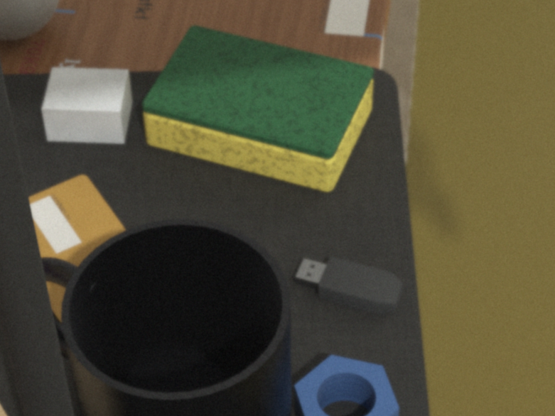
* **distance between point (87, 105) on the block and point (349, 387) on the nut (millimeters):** 204
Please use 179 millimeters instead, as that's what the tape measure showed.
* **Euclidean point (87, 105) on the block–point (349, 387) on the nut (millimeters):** 179
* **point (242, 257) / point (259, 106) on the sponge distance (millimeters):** 131
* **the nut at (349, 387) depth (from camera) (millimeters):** 538
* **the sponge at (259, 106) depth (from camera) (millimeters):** 616
